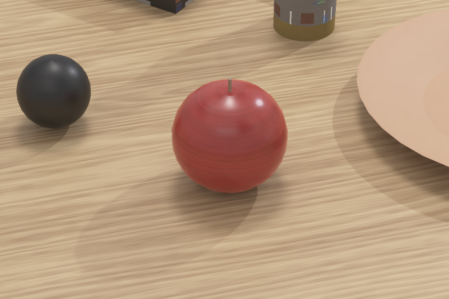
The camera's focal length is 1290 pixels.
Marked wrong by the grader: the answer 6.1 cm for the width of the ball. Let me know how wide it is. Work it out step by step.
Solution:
Depth: about 97.5 cm
Endpoints: (16, 91), (90, 91)
Apparent span = 90 - 16 = 74 px
Real span = depth * apparent span / focal length = 97.5 * 74 / 1290 = 5.6 cm
